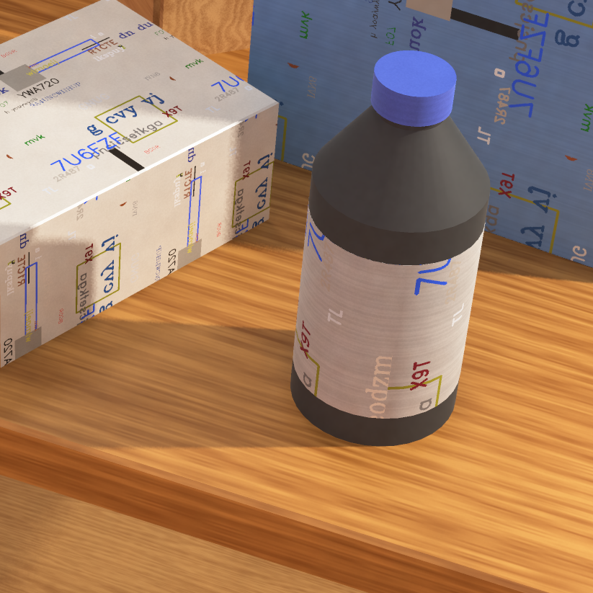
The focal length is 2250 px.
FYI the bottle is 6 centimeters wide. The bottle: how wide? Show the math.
True size ≈ 6.0 cm (from the question)
There's nothing to calculate: the width is 6.0 cm.
